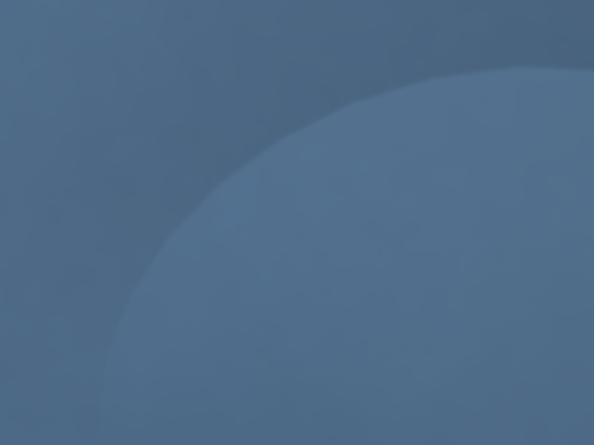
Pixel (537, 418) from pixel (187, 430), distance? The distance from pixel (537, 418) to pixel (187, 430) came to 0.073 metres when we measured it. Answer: 0.073 metres
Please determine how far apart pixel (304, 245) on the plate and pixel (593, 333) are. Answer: 0.06 metres
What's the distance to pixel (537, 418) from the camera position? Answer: 0.168 metres
